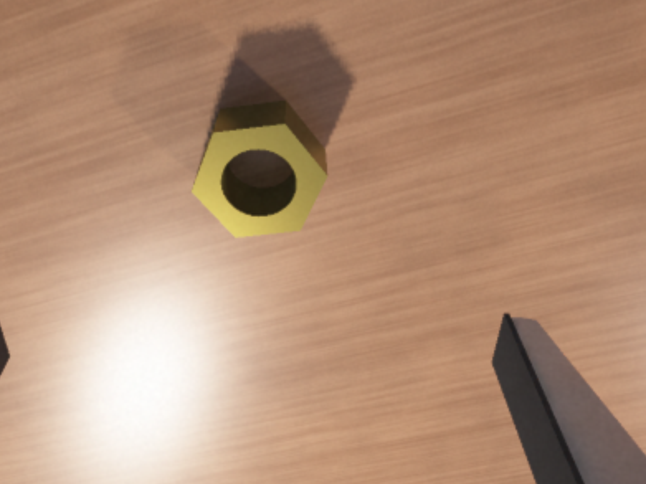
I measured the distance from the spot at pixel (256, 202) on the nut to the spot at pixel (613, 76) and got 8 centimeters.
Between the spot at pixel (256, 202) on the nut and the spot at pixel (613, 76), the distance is 8 centimeters.
